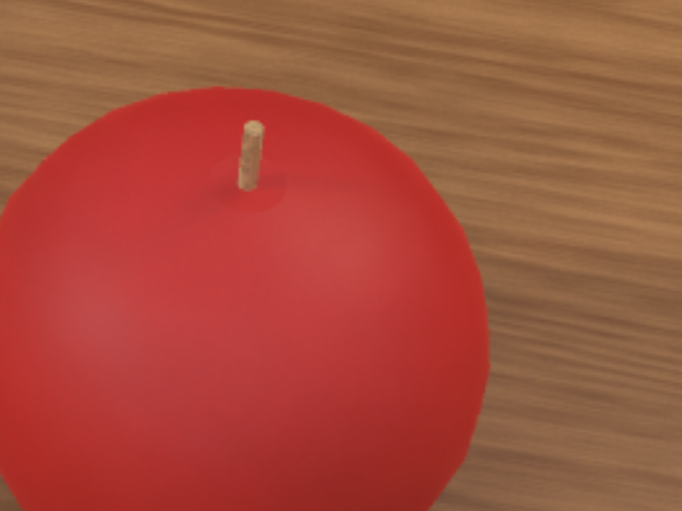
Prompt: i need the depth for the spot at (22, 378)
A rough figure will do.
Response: 43 centimetres

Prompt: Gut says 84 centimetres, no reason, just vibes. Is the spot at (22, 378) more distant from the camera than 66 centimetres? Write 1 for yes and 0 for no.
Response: 0

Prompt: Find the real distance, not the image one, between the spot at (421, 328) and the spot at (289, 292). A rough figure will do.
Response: 2 centimetres

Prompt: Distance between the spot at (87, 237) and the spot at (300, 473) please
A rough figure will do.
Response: 4 centimetres

